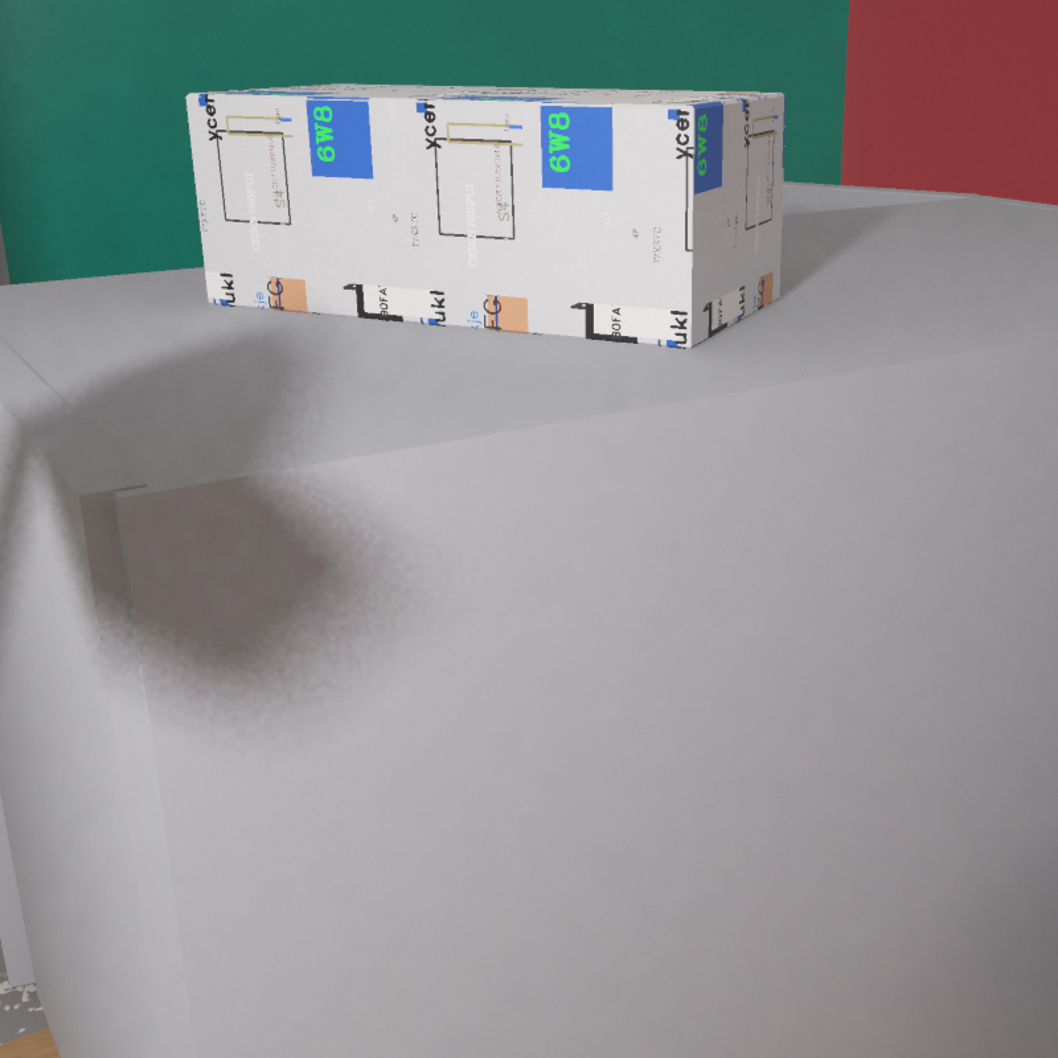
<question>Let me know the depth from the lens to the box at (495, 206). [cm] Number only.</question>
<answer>34.3</answer>
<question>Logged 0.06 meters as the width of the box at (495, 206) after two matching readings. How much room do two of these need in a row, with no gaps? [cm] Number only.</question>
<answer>12</answer>
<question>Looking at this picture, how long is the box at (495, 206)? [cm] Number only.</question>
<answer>15.9</answer>
